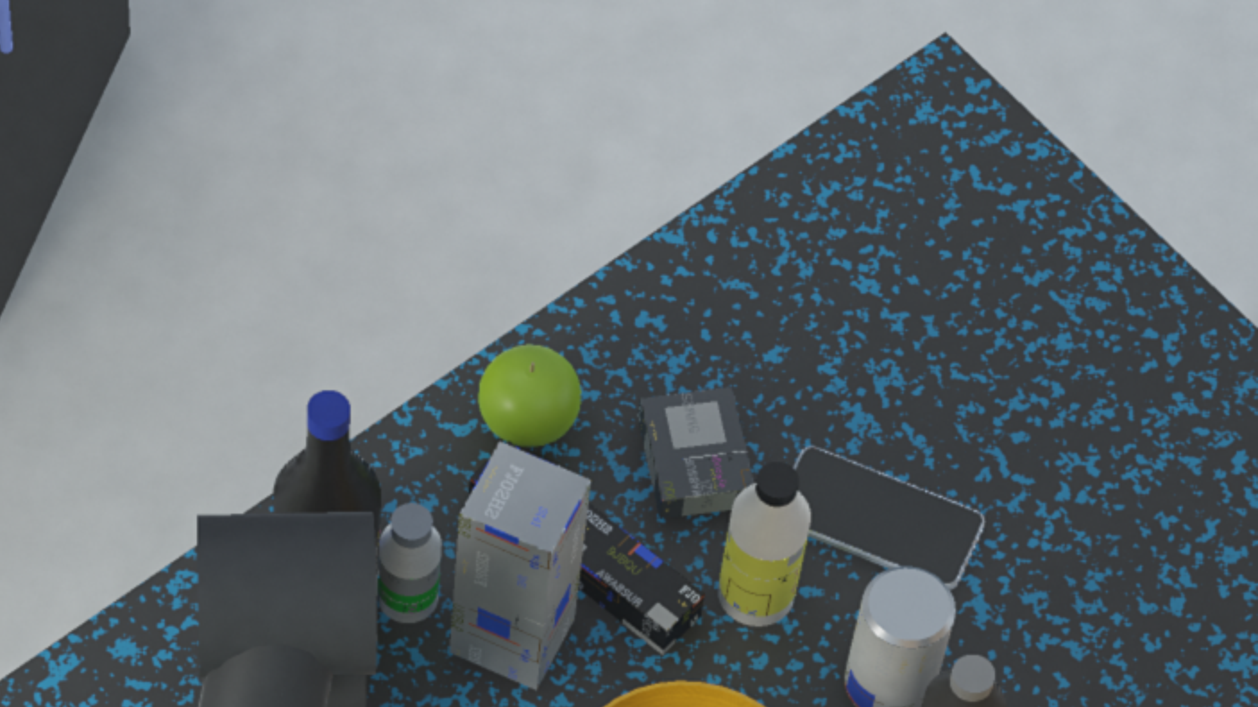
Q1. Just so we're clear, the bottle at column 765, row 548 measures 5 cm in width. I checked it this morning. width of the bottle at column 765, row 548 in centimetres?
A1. 5cm

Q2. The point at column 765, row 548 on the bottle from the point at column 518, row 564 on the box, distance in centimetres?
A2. 18cm

